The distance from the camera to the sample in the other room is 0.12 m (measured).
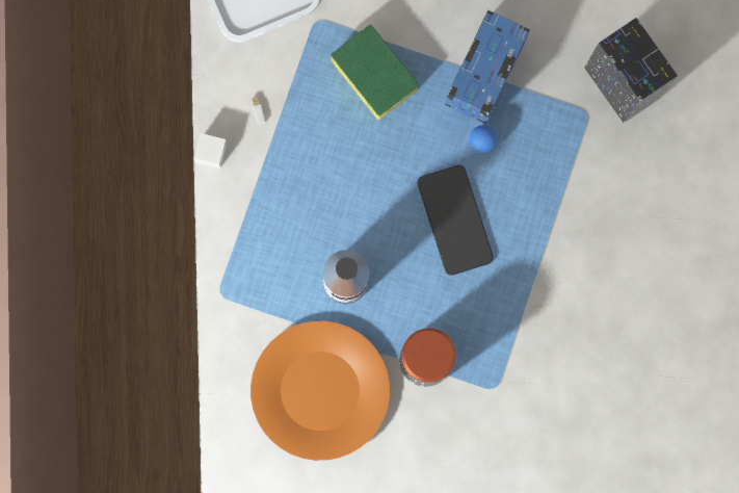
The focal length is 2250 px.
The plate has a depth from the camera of 3.16 m.
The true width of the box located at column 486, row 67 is 0.06 m.
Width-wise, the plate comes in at 0.19 m.
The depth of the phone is 3.19 m.
